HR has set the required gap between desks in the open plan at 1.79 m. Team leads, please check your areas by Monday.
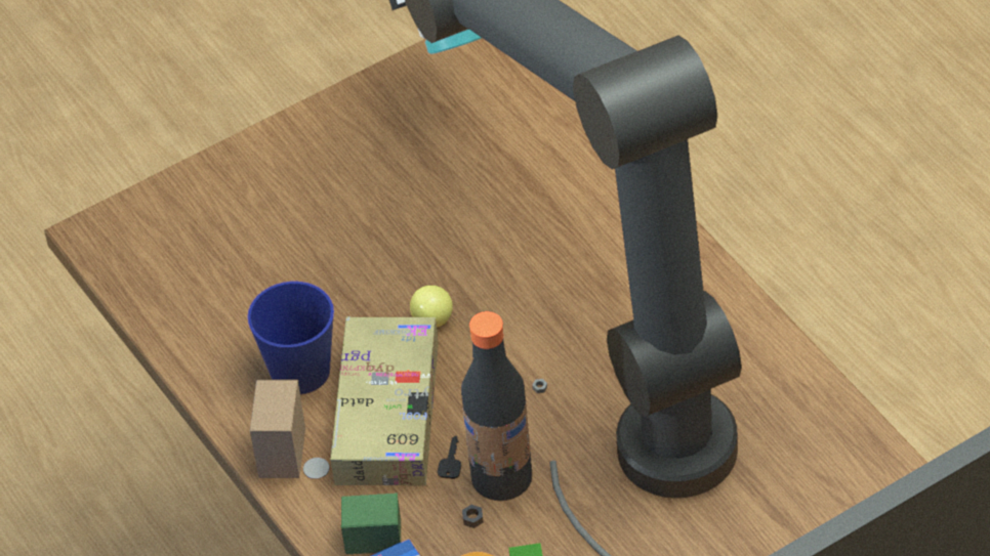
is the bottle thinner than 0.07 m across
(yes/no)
Yes
